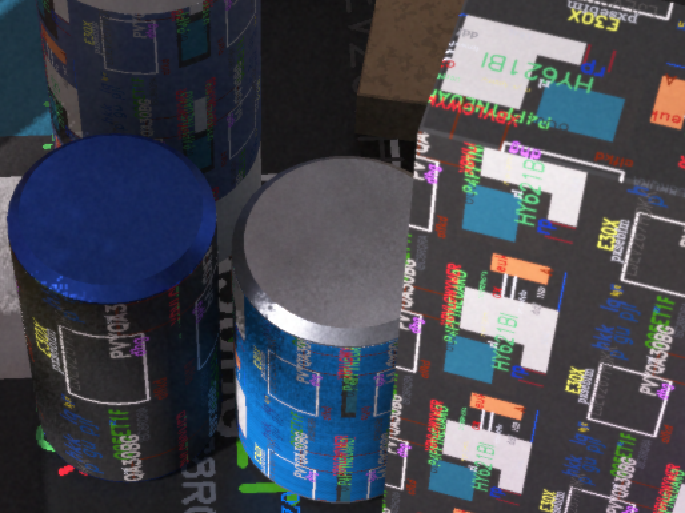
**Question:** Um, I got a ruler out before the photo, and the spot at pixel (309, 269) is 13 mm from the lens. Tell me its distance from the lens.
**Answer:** I think there's been a mix-up: it looks like 691 mm, not 13 mm.

